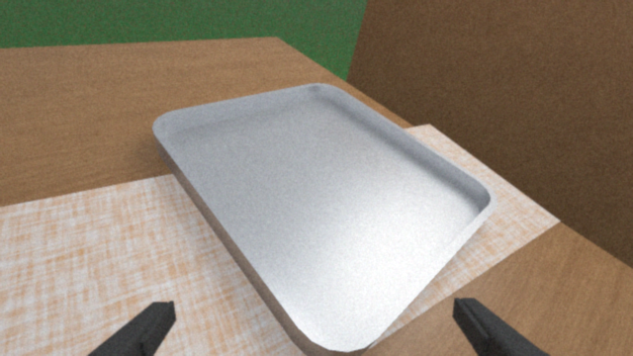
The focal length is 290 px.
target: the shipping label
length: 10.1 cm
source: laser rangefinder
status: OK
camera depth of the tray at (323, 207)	29 cm
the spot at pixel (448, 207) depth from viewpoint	32.6 cm
